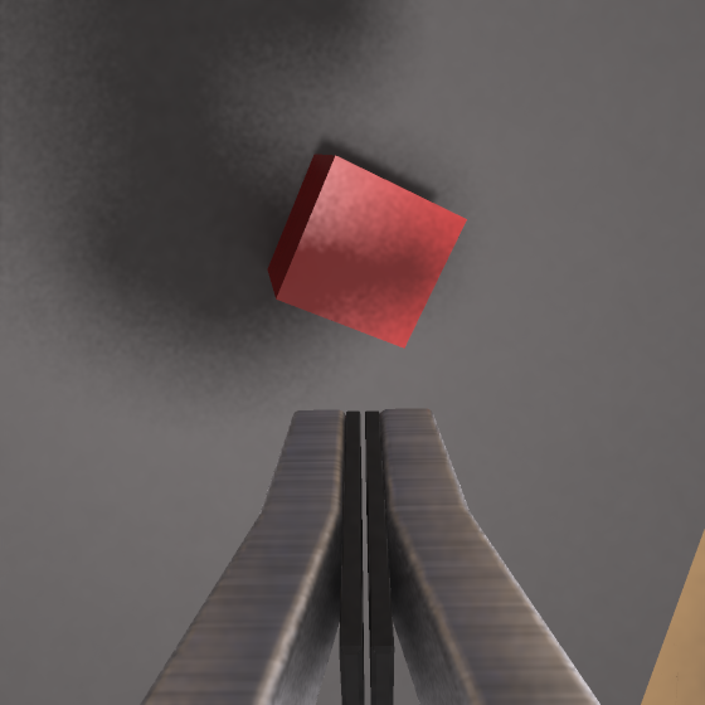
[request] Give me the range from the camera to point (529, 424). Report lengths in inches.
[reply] 11.5 inches
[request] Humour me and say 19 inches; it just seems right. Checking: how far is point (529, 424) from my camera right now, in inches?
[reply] 11.5 inches
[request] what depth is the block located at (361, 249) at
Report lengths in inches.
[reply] 7.5 inches
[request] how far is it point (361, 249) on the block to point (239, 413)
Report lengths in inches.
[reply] 4.2 inches
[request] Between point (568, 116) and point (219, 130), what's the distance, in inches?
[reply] 5.8 inches
